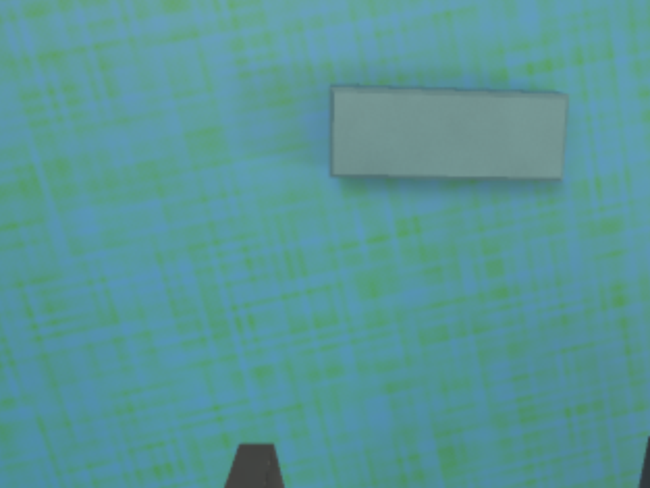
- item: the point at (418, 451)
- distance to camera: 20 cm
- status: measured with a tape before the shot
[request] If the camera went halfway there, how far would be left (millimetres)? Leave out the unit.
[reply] 100
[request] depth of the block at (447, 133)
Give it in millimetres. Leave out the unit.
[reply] 165
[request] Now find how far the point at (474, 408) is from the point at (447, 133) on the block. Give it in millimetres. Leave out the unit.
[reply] 74
